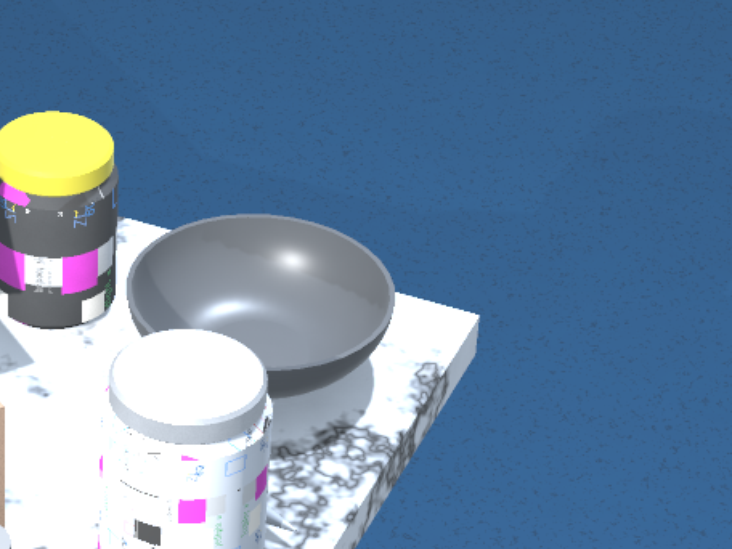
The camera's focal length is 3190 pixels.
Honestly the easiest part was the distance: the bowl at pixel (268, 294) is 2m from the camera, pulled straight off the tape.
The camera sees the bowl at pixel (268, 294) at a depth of 2m.
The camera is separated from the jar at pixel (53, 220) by 1.92m.
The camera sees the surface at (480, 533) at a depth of 3.34m.
